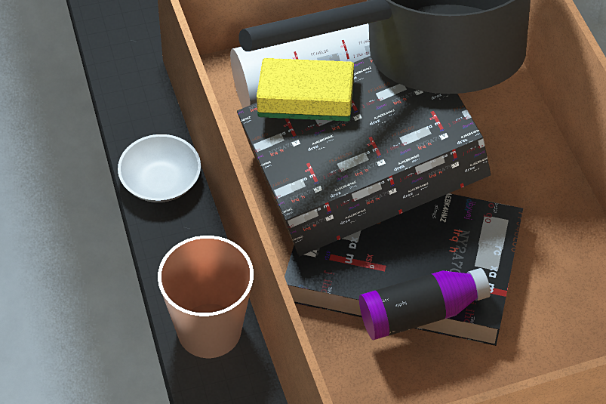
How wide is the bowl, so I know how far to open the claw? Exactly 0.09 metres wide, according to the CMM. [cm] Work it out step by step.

Real size ≈ 9.0 cm (given)
No estimate is needed, so the answer is 9.0 cm.
